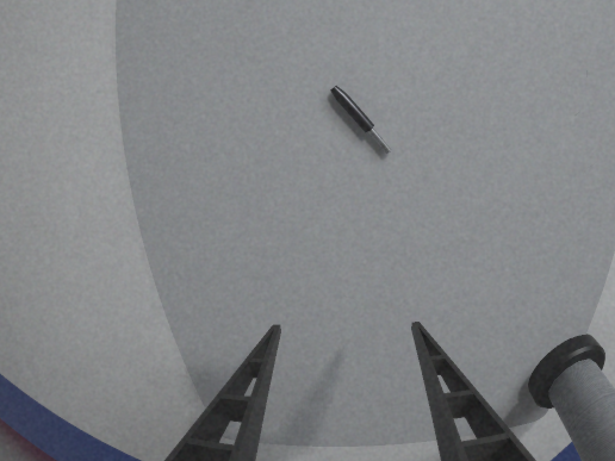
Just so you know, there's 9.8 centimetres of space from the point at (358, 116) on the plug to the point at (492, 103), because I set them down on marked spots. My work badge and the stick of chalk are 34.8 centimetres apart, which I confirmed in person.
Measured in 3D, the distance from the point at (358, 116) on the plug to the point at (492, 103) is 9.8 centimetres.
